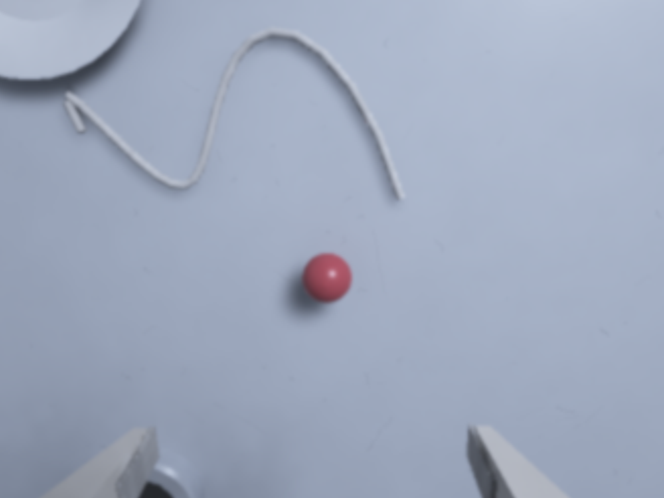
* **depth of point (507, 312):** 13.6 in
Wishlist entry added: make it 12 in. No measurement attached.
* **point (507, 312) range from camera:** 13.6 in
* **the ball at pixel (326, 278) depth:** 12.2 in
